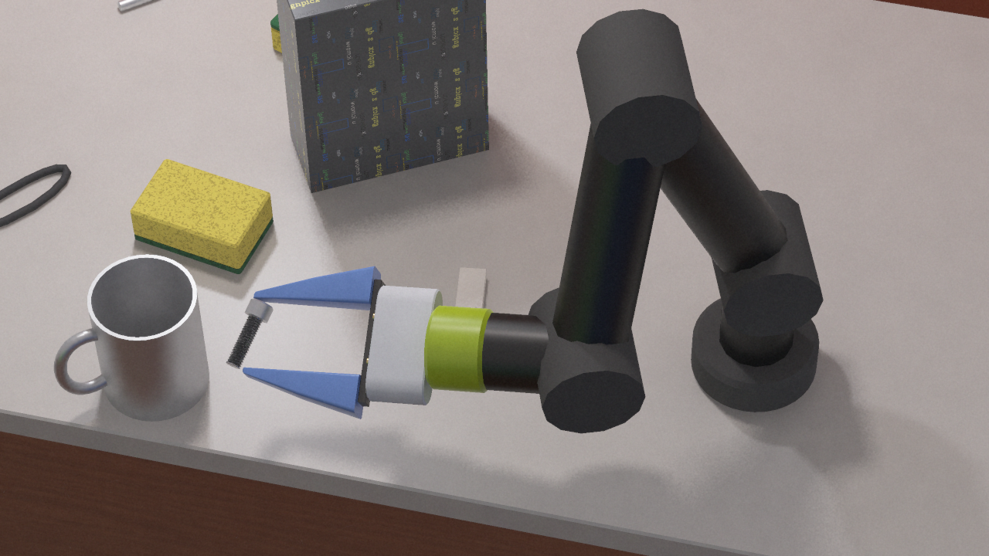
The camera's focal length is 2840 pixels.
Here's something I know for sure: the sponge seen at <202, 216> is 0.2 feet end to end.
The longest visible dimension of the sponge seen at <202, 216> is 0.2 feet.
